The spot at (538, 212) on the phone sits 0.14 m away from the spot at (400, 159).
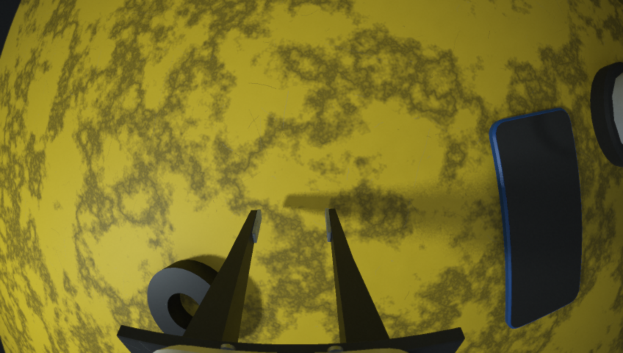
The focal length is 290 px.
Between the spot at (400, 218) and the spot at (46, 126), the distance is 0.451 m.
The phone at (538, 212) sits 0.198 m from the camera.
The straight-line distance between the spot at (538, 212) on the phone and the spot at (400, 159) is 0.14 m.
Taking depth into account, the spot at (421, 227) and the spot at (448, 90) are 0.116 m apart.
